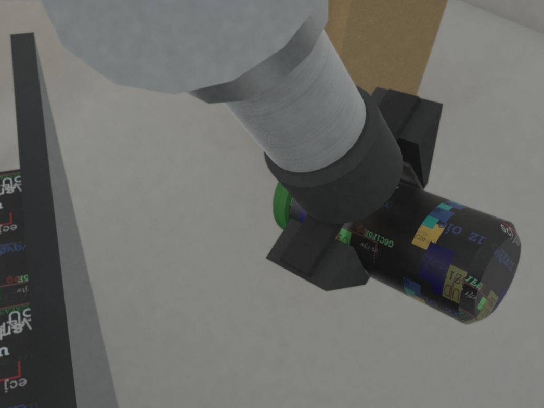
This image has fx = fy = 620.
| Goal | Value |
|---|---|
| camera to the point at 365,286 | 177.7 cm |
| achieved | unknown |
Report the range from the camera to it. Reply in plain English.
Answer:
It's 155.8 cm away.
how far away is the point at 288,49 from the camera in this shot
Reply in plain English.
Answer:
22.2 cm, roughly.
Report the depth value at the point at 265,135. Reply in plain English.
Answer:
It's 26.9 cm away.
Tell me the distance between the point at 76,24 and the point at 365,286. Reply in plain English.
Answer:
roughly 144.4 cm
